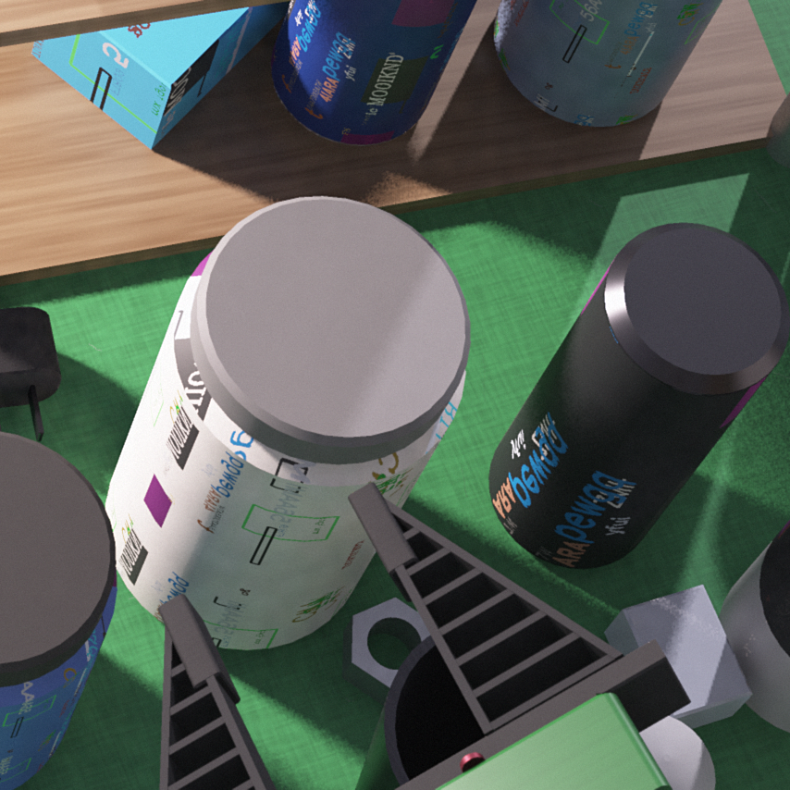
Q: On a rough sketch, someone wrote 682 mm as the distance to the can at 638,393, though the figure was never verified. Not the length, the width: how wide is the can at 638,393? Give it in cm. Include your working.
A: Depth ≈ 92.5 cm
Endpoints: (559, 348), (714, 445)
Size in the image = √((714 - 559)² + (445 - 348)²) = 183 px
Focal length ≈ 3260 px
Real size = depth · size in the image / focal length = 92.5 · 183 / 3260 = 5.2 cm
